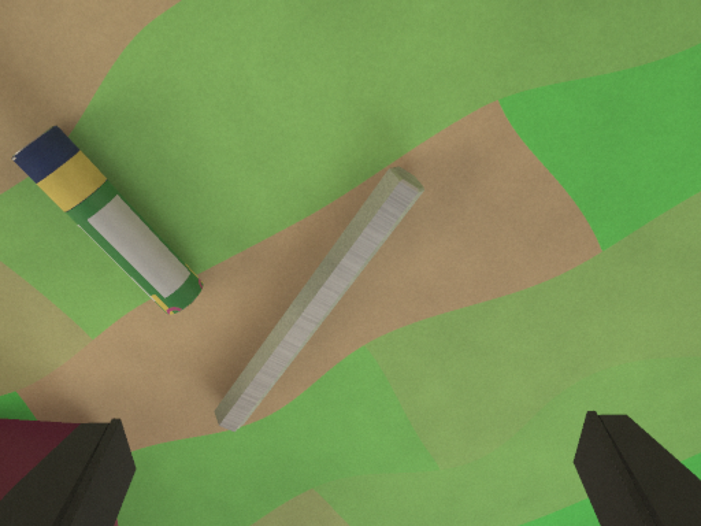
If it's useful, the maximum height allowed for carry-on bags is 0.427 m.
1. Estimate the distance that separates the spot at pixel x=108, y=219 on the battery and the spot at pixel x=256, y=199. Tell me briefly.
roughly 0.03 m
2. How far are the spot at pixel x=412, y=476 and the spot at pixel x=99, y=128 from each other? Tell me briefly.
Just about 0.128 m.
